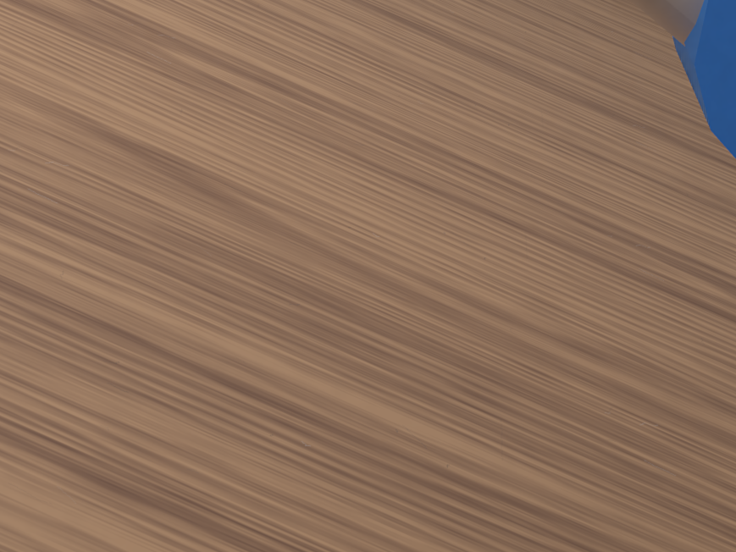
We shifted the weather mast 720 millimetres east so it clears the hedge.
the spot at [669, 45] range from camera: 2270 millimetres
